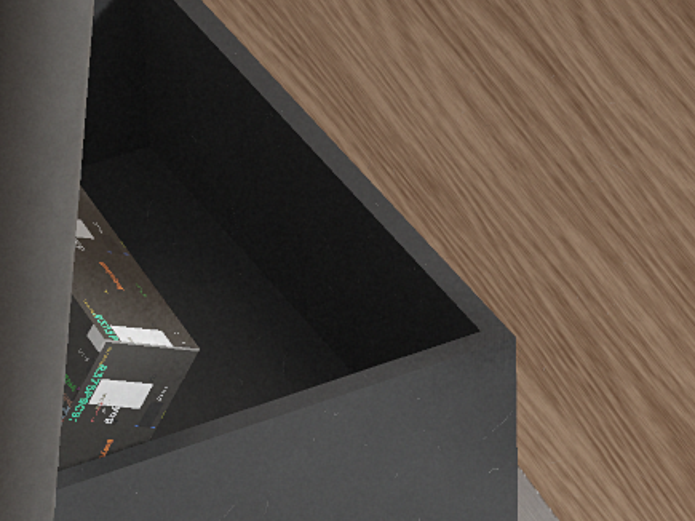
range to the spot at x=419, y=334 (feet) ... 13.6
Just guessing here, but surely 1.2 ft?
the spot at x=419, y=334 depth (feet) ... 13.6
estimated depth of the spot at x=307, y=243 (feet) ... 14
